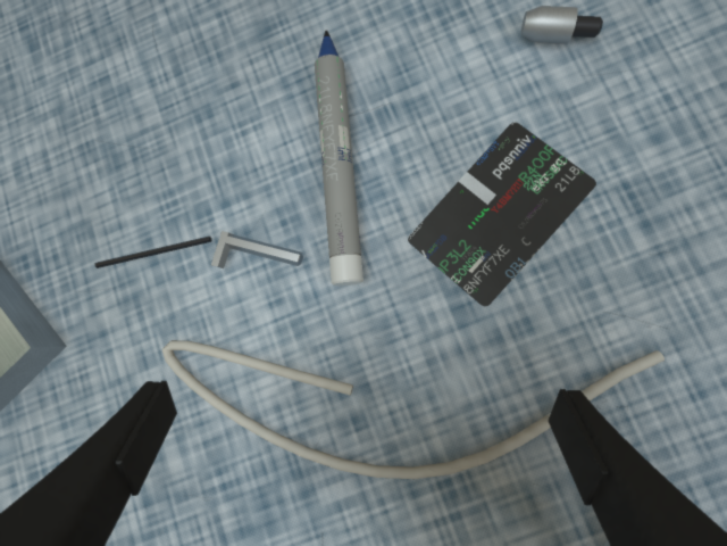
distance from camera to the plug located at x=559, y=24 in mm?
~209 millimeters

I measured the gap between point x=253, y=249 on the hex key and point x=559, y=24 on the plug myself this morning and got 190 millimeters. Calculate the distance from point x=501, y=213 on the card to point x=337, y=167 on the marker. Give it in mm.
~85 millimeters

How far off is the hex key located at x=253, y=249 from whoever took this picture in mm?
~217 millimeters

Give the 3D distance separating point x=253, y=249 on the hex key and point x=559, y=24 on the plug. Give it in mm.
190 millimeters

